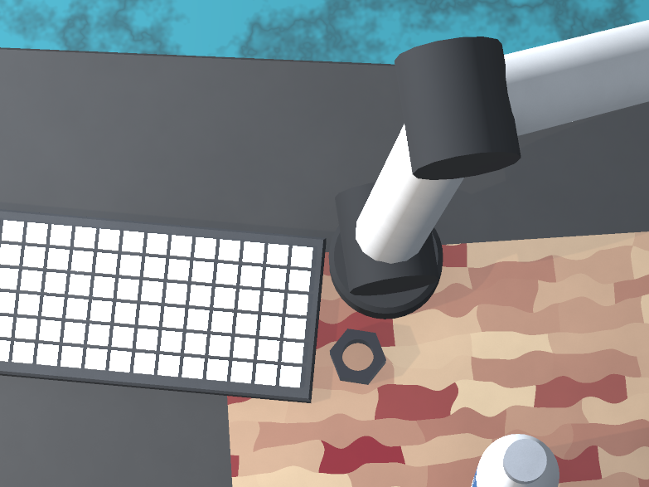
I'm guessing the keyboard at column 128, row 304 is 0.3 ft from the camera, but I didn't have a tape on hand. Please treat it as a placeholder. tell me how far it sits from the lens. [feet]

7.6

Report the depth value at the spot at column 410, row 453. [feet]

7.6

